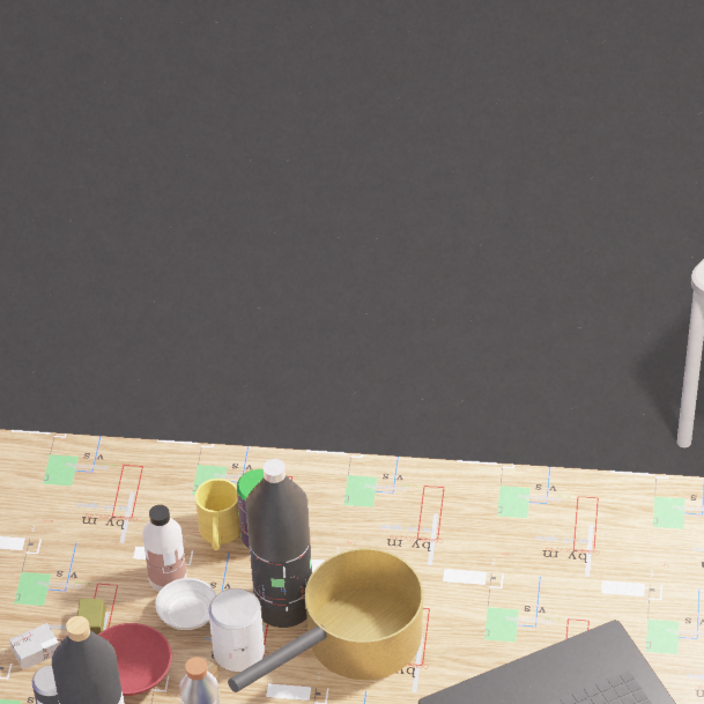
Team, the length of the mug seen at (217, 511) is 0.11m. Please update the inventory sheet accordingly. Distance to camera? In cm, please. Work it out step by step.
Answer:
Actual span = 11.0 cm (as stated)
Endpoints: (214, 479), (220, 544)
Span in the image = sqrt((220 - 214)^2 + (544 - 479)^2) = 65 px
Focal length: about 2630 px
Distance = focal length * actual span / span in the image = 2630 * 11.0 / 65 = 445.1 cm
